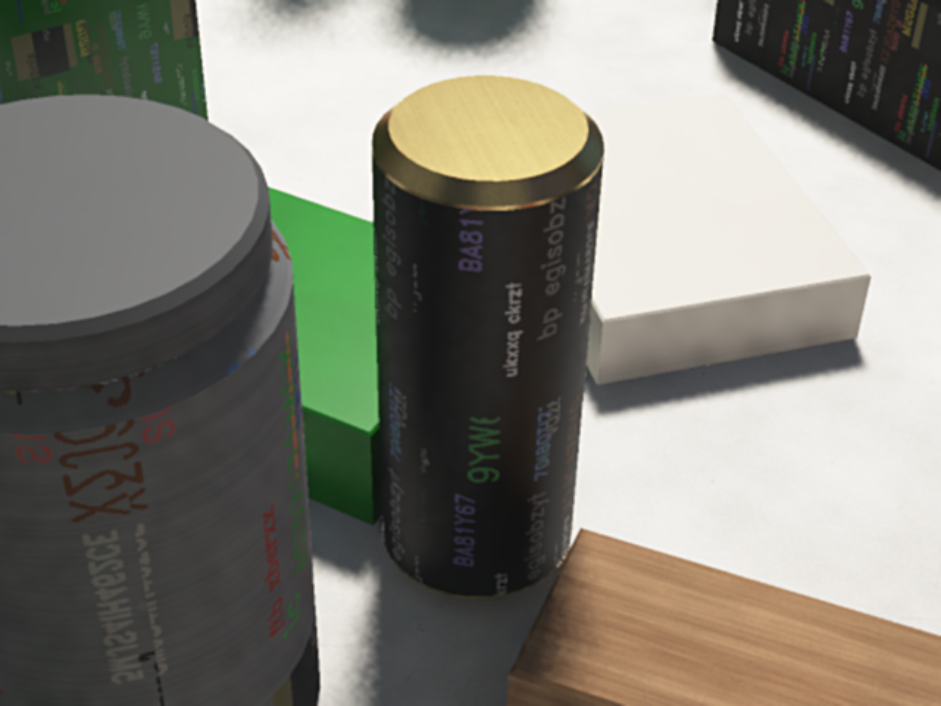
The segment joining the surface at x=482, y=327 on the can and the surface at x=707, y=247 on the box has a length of 17 cm.
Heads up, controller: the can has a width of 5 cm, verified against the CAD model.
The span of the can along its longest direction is 13 cm.
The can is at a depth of 35 cm.
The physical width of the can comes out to 5 cm.
